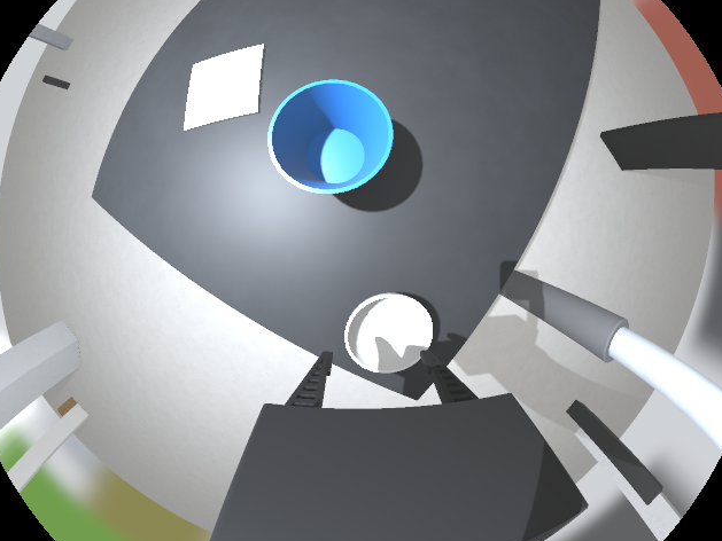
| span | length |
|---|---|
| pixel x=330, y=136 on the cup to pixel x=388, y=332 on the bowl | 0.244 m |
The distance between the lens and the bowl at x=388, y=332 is 0.308 m.
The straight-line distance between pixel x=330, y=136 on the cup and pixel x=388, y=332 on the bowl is 0.244 m.
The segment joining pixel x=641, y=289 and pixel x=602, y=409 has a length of 1.341 m.
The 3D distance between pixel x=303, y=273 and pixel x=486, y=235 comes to 0.23 m.
